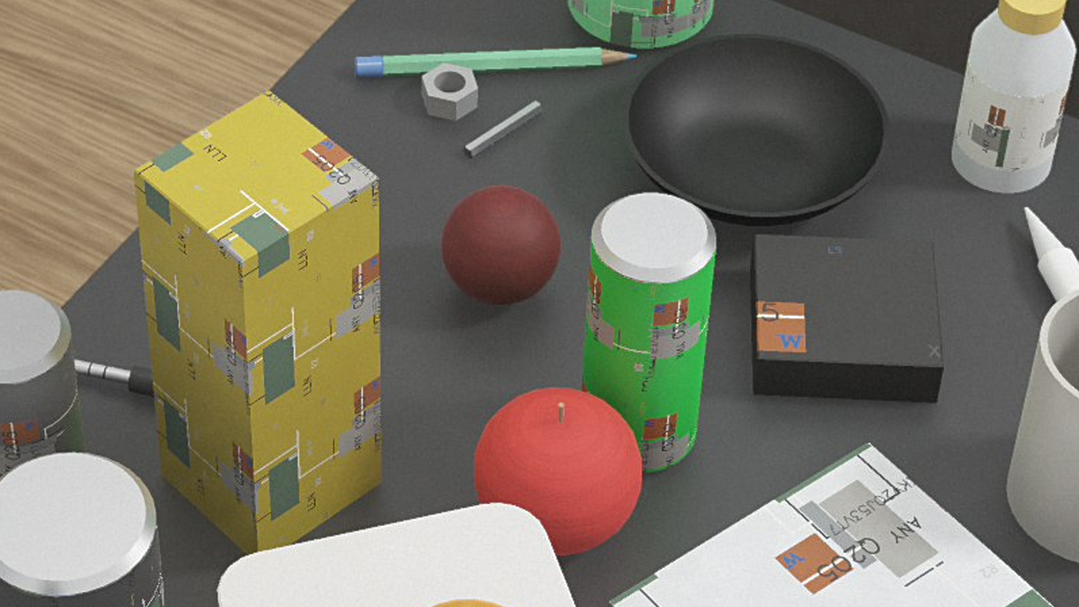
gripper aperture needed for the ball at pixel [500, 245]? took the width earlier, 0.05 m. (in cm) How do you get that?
Physical size ≈ 5.0 cm, as given
So the width is 5.0 cm.
